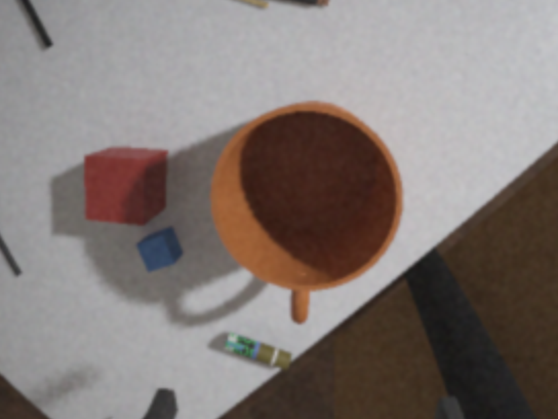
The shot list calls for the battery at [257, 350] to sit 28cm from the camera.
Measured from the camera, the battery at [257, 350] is 32cm away.
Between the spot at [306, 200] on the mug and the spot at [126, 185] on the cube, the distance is 12cm.
